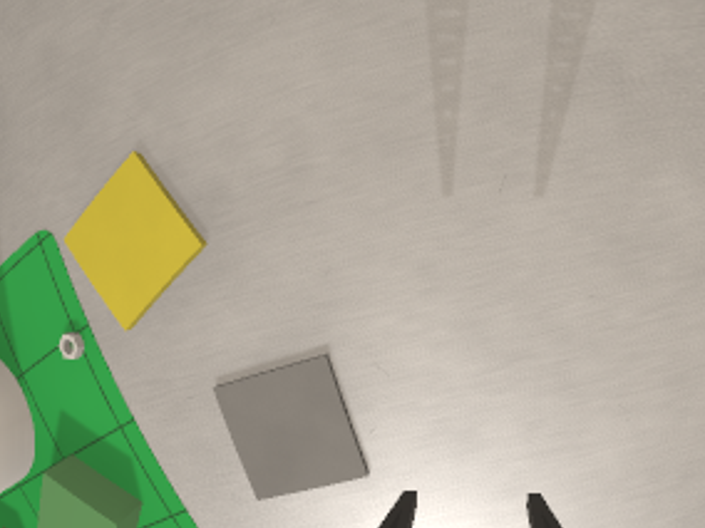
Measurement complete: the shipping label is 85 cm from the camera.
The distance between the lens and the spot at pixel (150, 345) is 26.2 cm.
